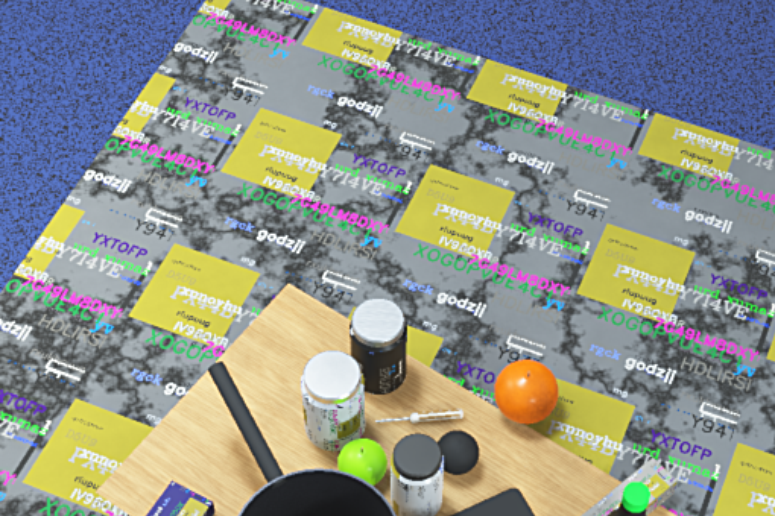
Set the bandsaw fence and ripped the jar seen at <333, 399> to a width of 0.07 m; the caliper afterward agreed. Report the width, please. 0.07 m
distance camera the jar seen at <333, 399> 1.84 m
